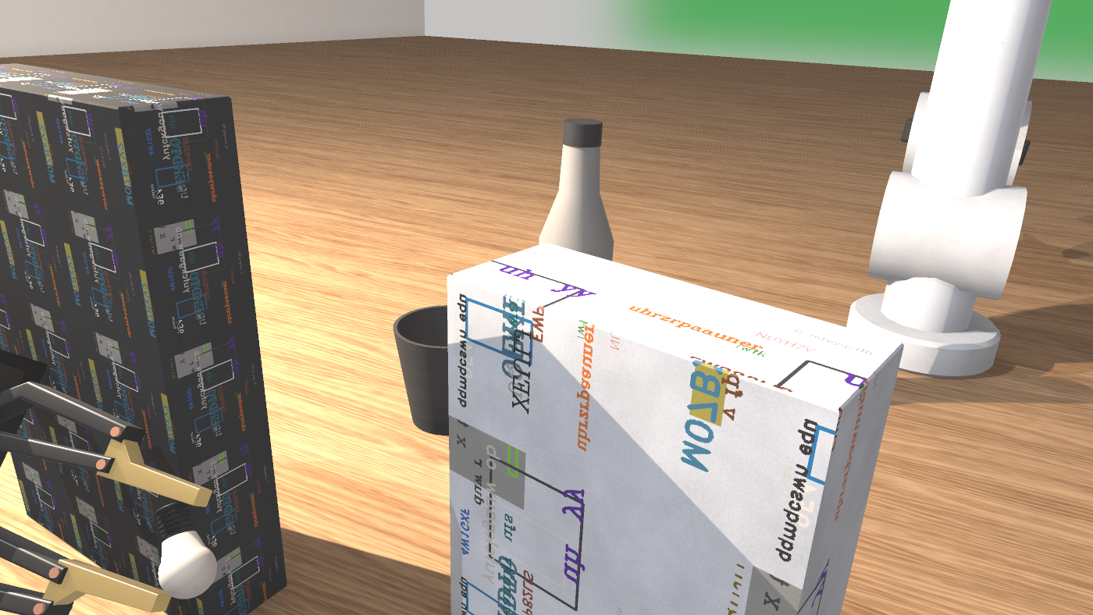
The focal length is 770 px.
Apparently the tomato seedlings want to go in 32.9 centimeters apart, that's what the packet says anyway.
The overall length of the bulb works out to 4 centimeters.
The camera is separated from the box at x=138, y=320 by 33.7 centimeters.
